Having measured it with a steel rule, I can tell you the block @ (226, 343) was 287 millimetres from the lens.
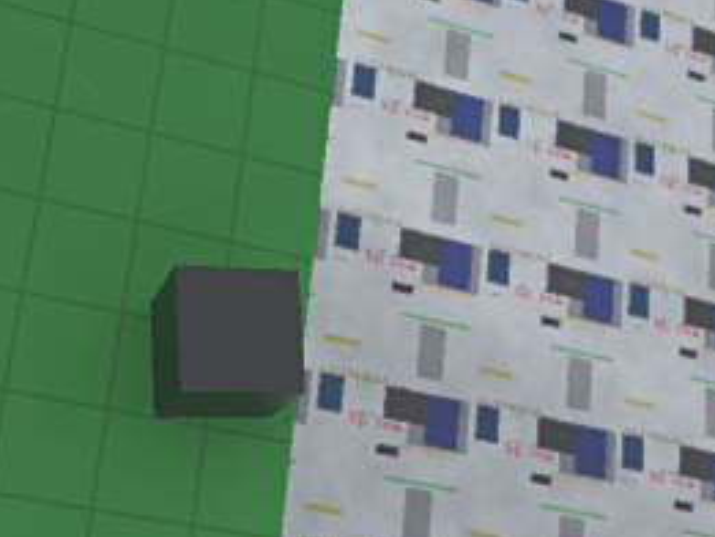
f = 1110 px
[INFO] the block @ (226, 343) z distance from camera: 287 millimetres
